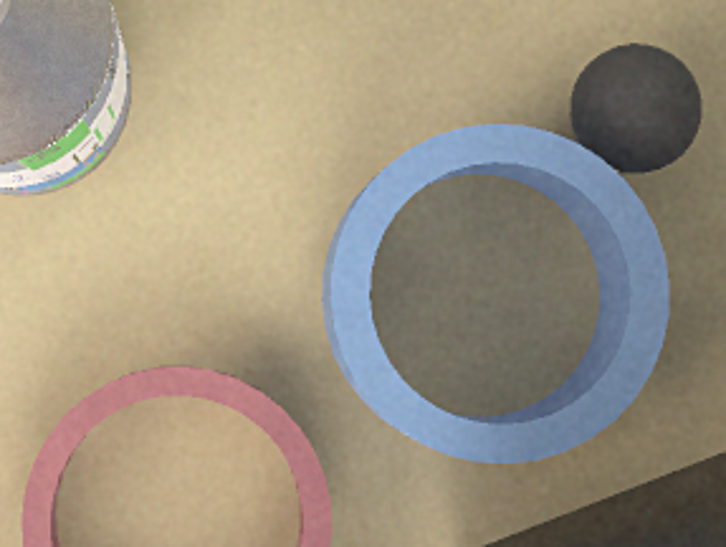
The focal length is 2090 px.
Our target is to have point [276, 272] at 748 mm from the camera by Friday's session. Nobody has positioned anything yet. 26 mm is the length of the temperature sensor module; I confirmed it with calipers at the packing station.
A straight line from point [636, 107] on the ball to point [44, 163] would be 182 mm long.
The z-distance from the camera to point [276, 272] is 657 mm.
